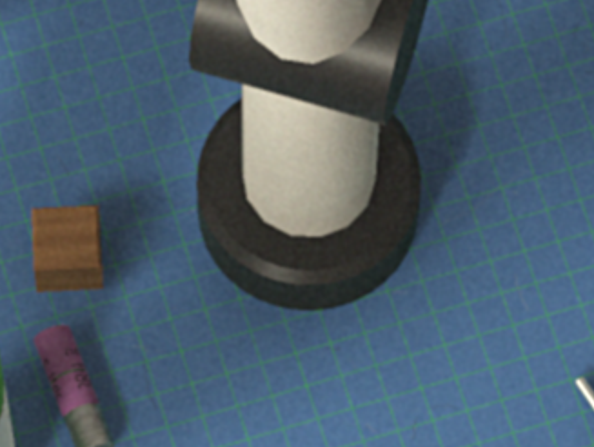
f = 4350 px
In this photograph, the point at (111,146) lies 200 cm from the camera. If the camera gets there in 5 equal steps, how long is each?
Going by the figure you gave, it's 40 cm.
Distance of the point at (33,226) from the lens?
195 cm from the camera.
